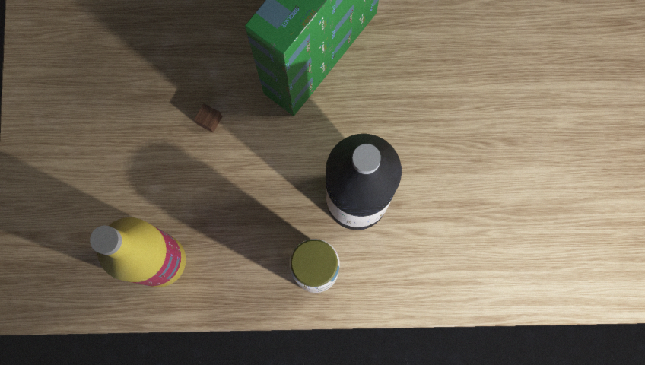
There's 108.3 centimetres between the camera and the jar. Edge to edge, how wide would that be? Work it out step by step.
Depth = 108.3 cm (as stated)
Edge pixels: (289, 265), (339, 265)
Size in pixels = 339 - 289 = 50 px
Focal length ≈ 860 px
True size = depth × size in pixels / focal length = 108.3 × 50 / 860 = 6.3 cm
